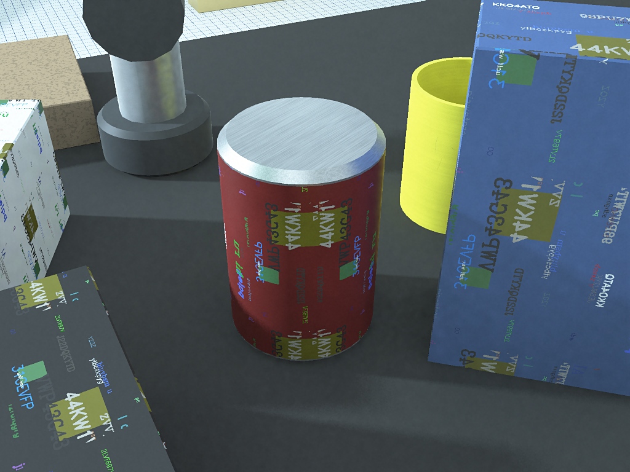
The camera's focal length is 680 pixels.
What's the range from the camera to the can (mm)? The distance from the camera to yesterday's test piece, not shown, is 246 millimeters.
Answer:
Estimated at 283 millimeters.
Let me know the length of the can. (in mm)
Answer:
It comes to about 126 millimeters.
